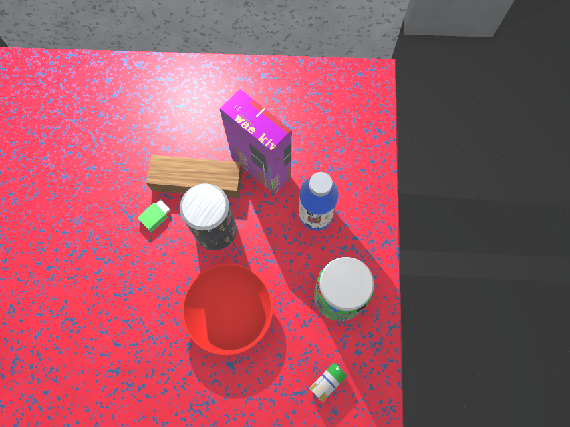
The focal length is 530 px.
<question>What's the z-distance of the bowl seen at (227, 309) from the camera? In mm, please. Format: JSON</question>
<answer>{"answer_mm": 784}</answer>
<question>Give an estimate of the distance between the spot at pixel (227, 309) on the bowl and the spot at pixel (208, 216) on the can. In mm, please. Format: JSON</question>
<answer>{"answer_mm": 160}</answer>
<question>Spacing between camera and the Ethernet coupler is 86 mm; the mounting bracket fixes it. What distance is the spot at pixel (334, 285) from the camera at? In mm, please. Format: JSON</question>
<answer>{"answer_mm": 683}</answer>
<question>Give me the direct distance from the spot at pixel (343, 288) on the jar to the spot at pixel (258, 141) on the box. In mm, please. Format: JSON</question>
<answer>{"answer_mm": 220}</answer>
